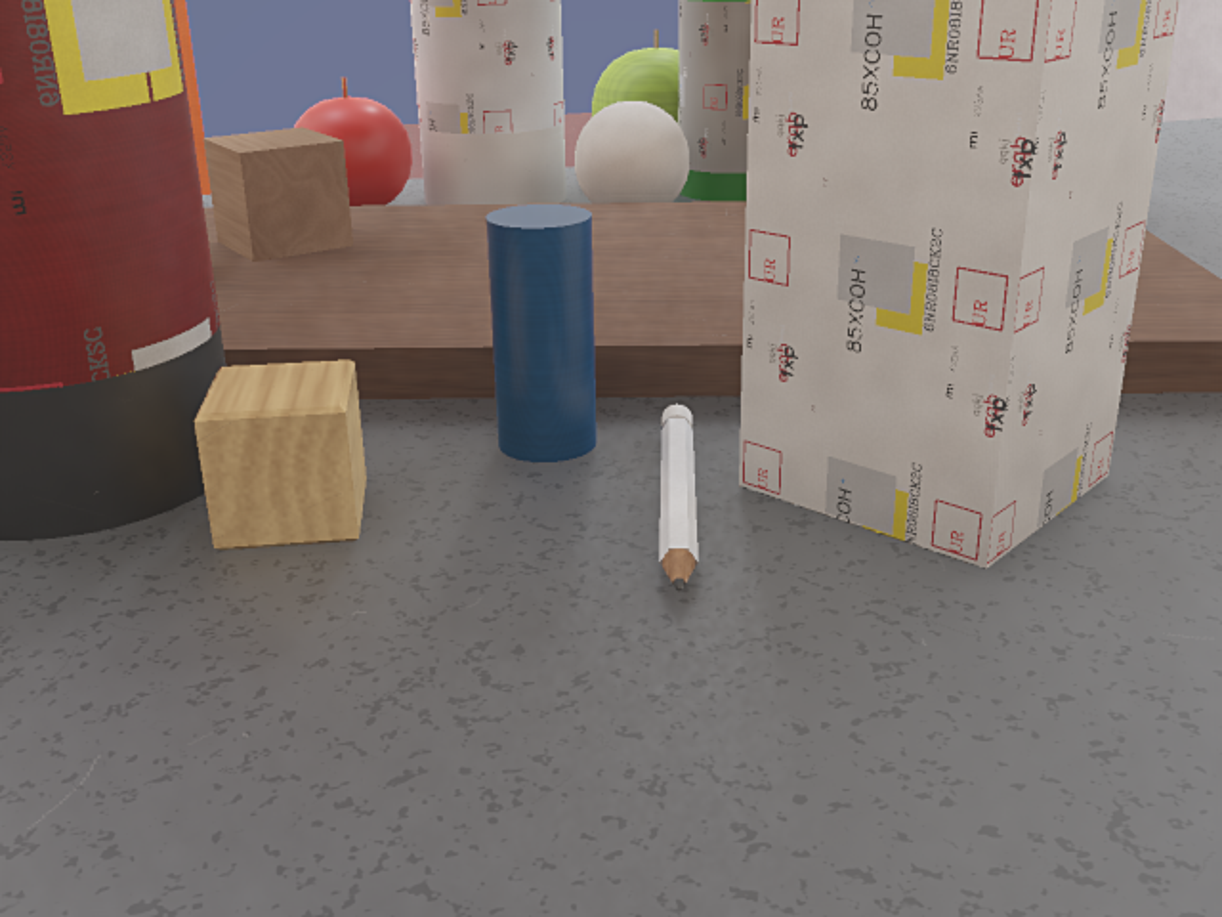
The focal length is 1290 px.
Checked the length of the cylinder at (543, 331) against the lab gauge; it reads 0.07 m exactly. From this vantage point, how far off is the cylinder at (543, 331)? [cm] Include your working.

True size = 7.0 cm (as stated)
Opposite edges: (538, 204), (546, 460)
Size in pixels = sqrt((546 - 538)**2 + (460 - 204)**2) = 256 px
Distance = focal length * true size / size in pixels = 1290 * 7.0 / 256 = 35.3 cm
